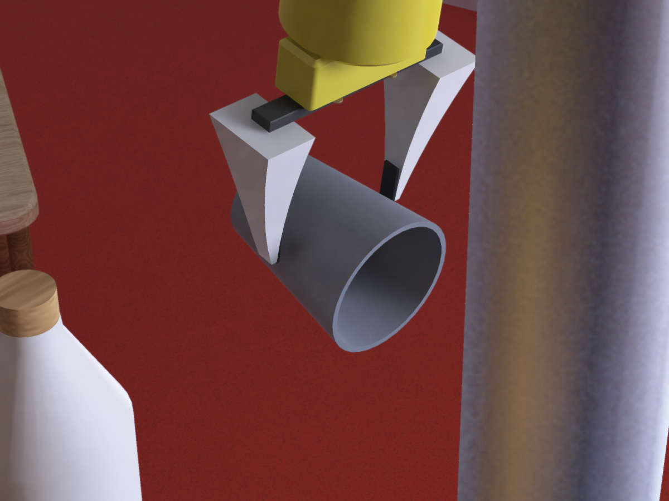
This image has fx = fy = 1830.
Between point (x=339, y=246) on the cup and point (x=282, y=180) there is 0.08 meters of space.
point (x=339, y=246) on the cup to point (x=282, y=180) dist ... 0.08 meters.
